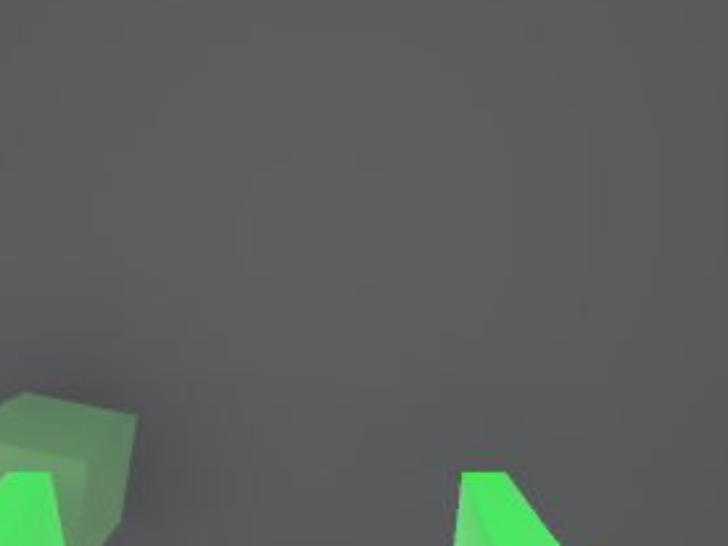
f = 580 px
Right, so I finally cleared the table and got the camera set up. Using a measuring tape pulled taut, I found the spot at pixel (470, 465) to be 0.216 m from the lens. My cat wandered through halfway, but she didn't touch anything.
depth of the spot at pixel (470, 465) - 0.216 m.
